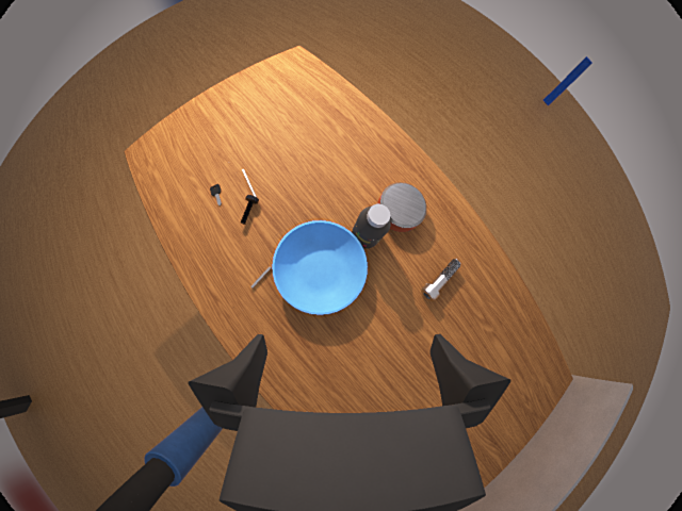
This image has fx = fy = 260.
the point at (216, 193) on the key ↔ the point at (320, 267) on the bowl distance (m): 0.24
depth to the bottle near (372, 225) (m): 0.35
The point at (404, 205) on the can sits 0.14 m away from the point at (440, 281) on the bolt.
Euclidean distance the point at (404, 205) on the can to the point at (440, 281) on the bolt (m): 0.14
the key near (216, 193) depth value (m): 0.42
